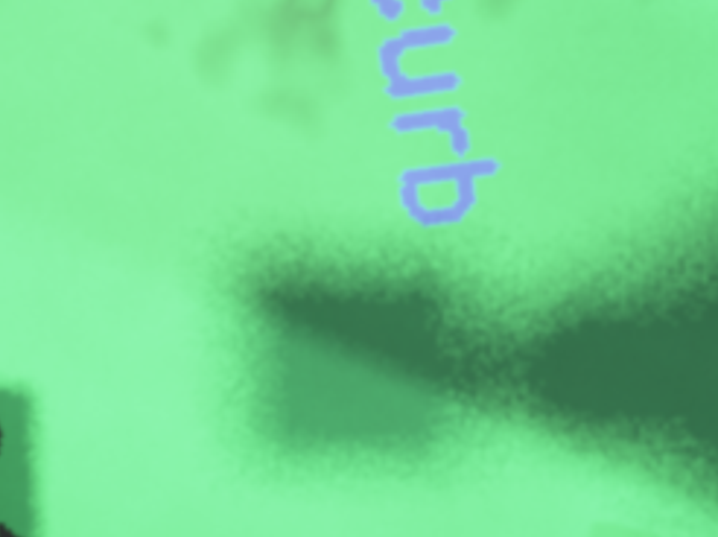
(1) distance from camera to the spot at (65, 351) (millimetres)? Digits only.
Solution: 166
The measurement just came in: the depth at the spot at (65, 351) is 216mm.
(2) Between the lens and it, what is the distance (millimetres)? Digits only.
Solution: 216
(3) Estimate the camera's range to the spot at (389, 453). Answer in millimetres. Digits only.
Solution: 224
